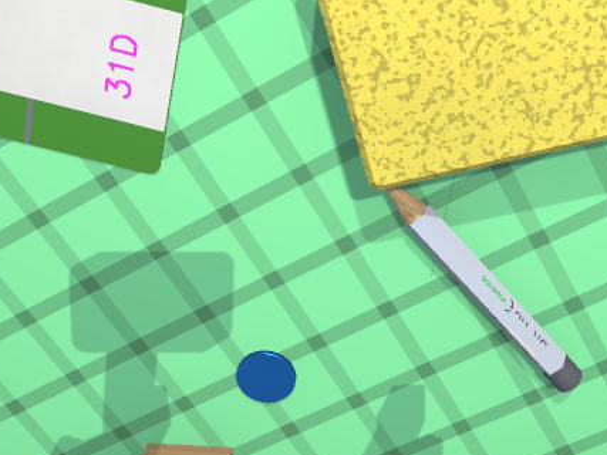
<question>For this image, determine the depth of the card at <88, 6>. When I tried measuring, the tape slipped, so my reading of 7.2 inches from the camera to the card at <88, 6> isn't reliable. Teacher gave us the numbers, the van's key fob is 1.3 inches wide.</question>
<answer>Approx. 8.5 inches</answer>
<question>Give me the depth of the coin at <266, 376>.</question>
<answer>Approx. 10.4 inches</answer>
